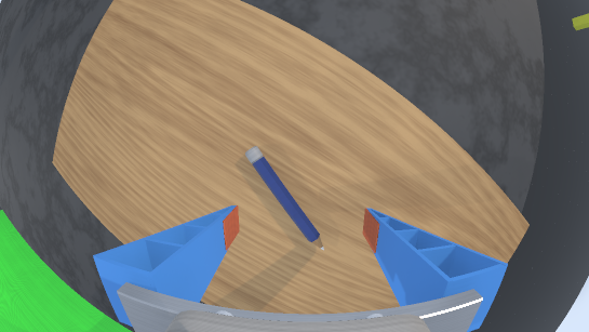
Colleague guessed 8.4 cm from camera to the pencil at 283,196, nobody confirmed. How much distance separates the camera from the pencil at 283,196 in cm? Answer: Approx. 15.1 centimetres.
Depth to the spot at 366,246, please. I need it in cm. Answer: Approx. 16.5 centimetres.
